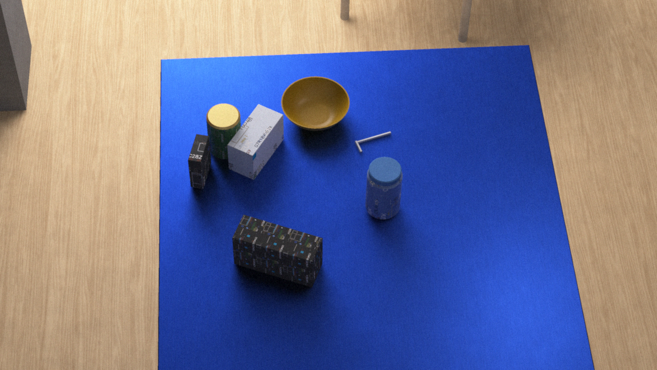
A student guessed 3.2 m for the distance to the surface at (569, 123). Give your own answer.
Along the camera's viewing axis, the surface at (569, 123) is 4.3 m out.
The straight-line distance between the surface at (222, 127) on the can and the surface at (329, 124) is 0.3 m.
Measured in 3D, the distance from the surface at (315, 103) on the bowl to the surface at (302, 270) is 0.5 m.
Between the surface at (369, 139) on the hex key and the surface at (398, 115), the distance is 0.1 m.
